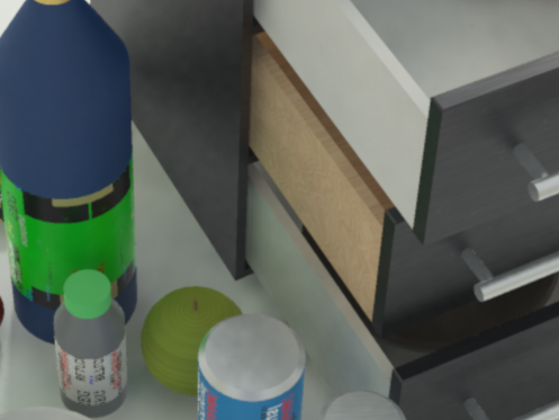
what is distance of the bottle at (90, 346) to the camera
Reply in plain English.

About 1.199 meters from the camera.

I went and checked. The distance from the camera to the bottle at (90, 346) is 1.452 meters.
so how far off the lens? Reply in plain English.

1.452 meters from the camera.

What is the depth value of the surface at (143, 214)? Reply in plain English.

That's 1.669 meters.

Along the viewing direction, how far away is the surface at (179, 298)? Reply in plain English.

1.506 meters from the camera.

